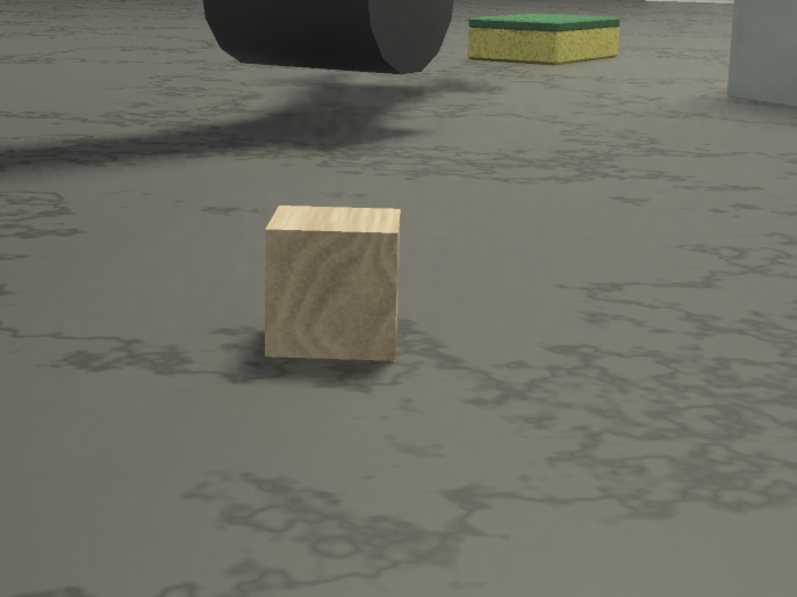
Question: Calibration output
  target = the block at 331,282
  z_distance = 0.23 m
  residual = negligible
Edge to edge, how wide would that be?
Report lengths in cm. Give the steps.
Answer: Distance ≈ 23.0 cm (from the question)
Endpoints: (265, 281), (397, 284)
Apparent size = √((397 − 265)² + (284 − 281)²) = 132 px
Focal length ≈ 1400 px
Physical size = distance × apparent size / focal length = 23.0 × 132 / 1400 = 2.2 cm
